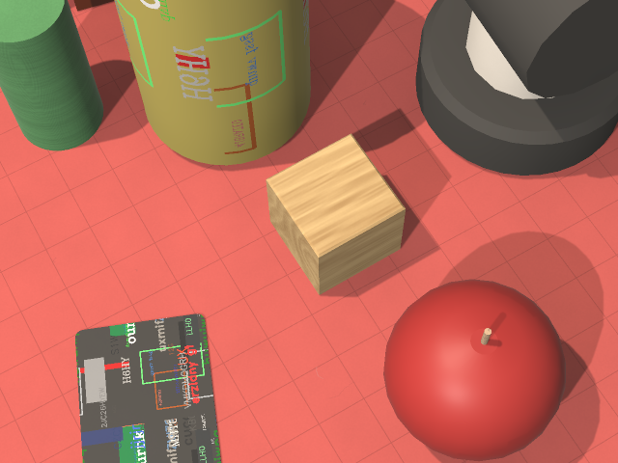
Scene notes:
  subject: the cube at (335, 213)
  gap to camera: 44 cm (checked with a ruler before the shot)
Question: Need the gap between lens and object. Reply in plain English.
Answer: The answer is 44 cm.

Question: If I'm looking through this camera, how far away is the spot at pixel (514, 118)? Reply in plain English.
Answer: Depth: 46.4 cm.

